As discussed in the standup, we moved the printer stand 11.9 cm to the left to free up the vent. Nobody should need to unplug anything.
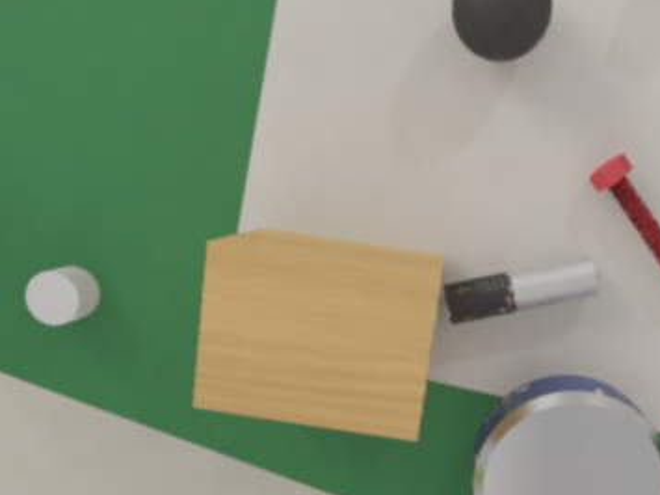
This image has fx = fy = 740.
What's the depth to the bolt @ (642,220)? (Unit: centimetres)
30.2 cm.
